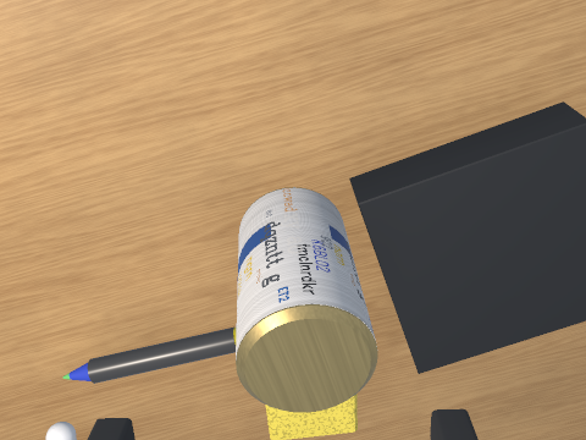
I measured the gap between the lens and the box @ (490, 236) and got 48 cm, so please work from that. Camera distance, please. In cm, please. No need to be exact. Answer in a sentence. The range from the camera to the box @ (490, 236) is 48 cm.
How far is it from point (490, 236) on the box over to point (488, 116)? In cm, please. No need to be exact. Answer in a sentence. Point (490, 236) on the box and point (488, 116) are 10 cm apart.
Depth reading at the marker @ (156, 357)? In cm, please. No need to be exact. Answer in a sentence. The depth of the marker @ (156, 357) is 55 cm.
